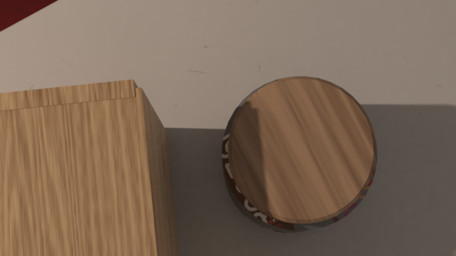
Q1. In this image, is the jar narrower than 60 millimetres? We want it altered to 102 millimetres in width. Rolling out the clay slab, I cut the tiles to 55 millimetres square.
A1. Nope

